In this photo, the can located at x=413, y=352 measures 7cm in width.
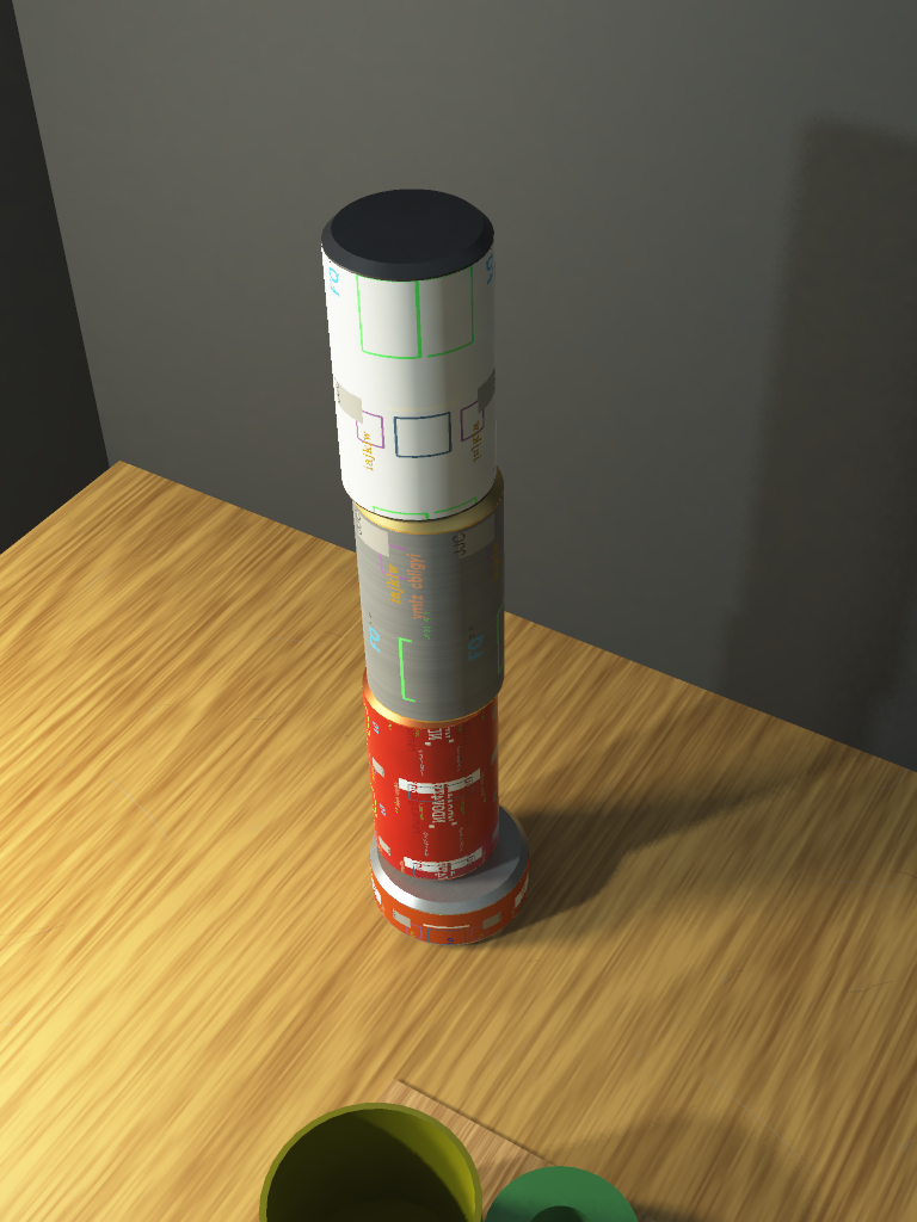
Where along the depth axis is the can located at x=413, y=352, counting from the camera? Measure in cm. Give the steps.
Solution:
Real size = 7.0 cm (your figure)
Opposite edges: (331, 357), (494, 354)
Apparent size = √((494 - 331)² + (357 - 354)²) = 163 px
Focal length ≈ 1600 px
Distance = focal length · real size / apparent size = 1600 · 7.0 / 163 = 68.7 cm
